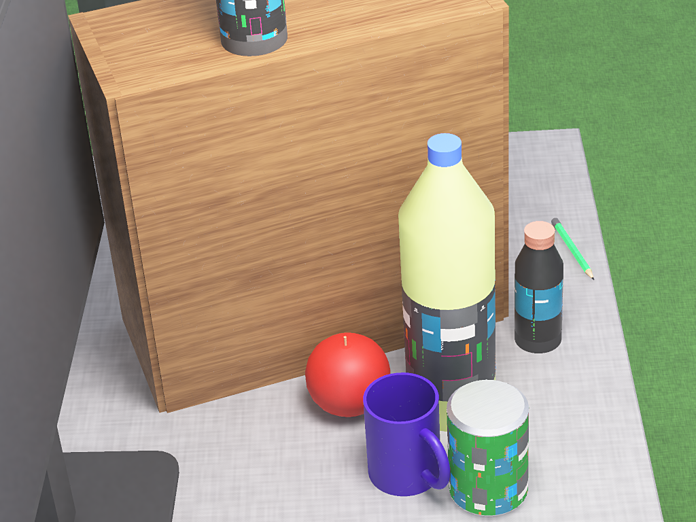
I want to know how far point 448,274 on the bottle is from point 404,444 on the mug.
0.5 feet
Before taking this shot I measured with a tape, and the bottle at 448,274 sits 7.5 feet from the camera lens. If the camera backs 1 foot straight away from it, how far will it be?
It works out to 8.5 feet.
